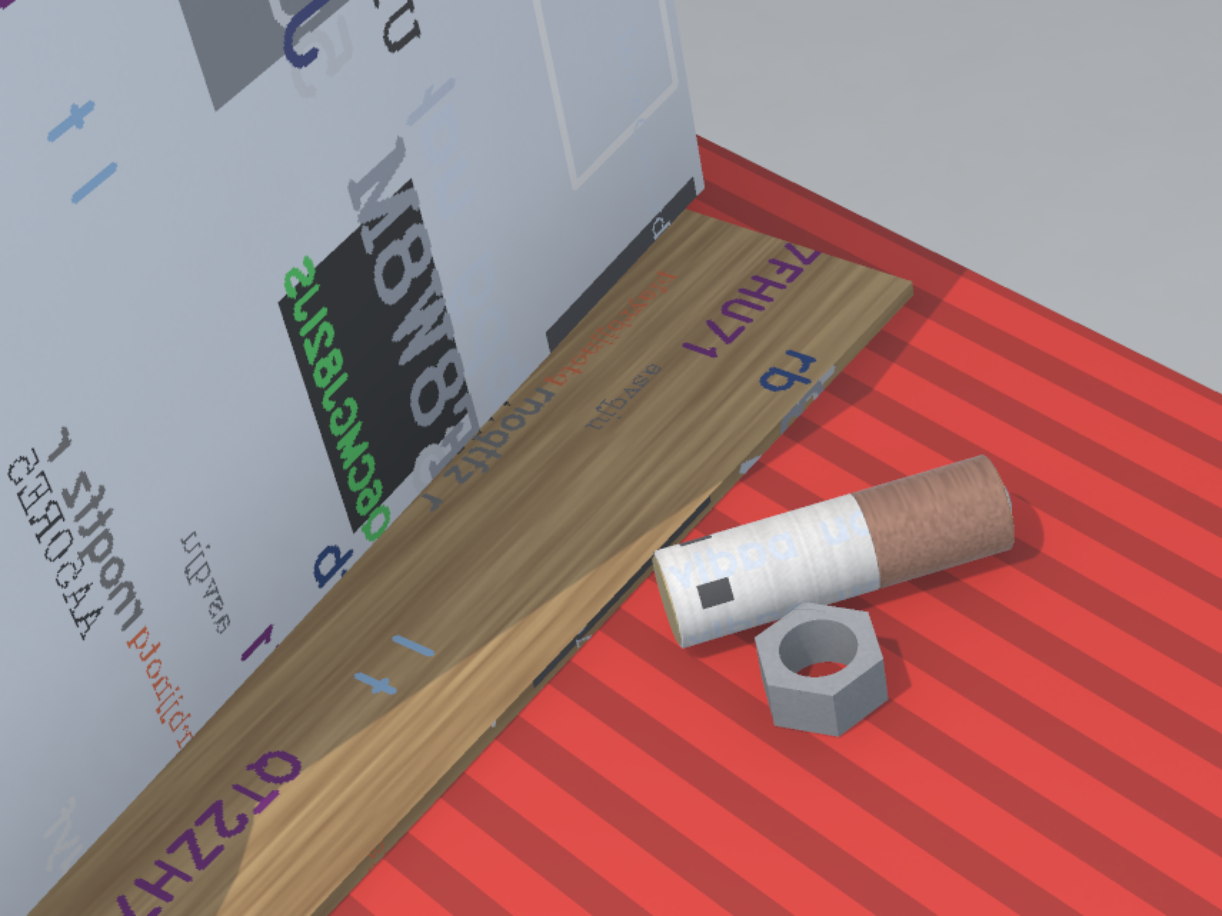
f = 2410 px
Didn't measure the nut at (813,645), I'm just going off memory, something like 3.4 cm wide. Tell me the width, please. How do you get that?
Distance from the camera ≈ 32.5 cm
Edge pixels: (763, 685), (880, 653)
Apparent span = √((880 - 763)² + (685 - 653)²) = 121 px
Real span = distance from the camera · apparent span / focal length = 32.5 · 121 / 2410 = 1.6 cm
